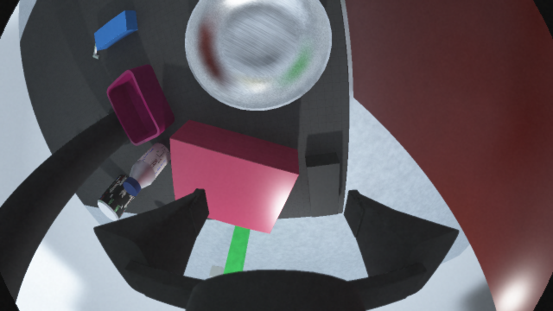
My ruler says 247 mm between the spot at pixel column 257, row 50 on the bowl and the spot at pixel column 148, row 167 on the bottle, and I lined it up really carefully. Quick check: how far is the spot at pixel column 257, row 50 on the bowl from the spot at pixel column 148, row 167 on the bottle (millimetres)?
247
